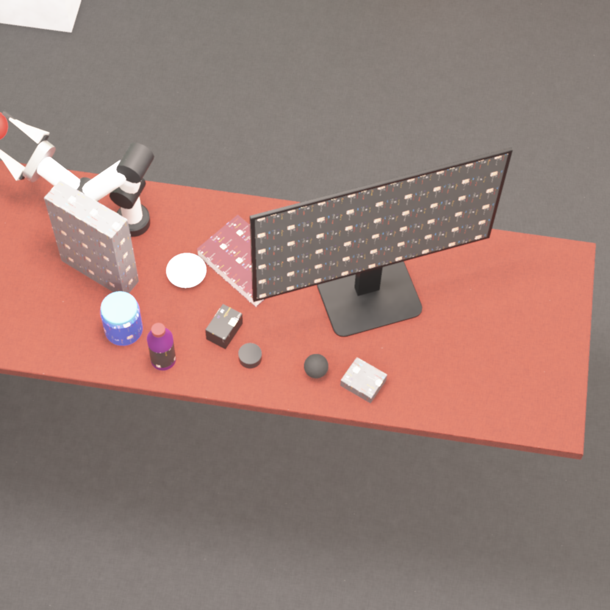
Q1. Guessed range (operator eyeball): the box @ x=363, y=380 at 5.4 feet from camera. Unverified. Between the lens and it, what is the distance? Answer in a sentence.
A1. The range from the camera to the box @ x=363, y=380 is 10 feet.

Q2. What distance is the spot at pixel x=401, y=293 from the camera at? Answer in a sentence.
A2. The spot at pixel x=401, y=293 has a depth from the camera of 10.4 feet.

